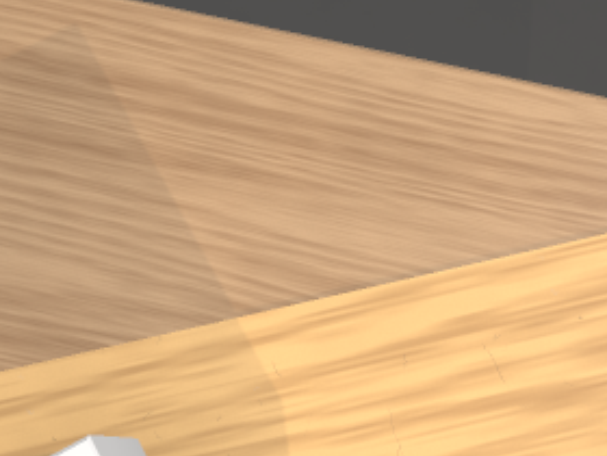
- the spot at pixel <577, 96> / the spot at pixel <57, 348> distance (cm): 18.2
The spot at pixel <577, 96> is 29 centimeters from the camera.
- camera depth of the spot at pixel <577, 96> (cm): 29
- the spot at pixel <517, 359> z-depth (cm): 26.7
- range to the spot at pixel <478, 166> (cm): 28.3
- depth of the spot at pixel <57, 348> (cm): 26.1
